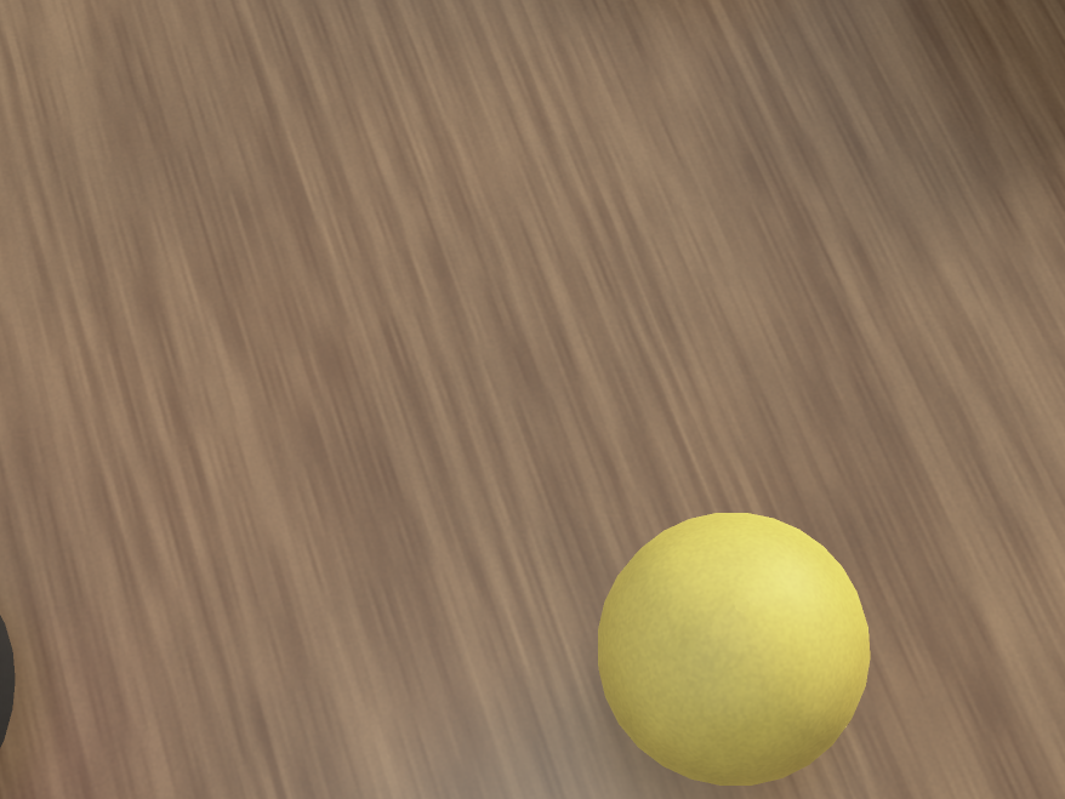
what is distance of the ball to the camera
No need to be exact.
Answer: That's 22 centimeters.
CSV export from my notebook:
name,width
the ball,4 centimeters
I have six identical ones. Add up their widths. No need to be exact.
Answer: That would be 24 centimeters.
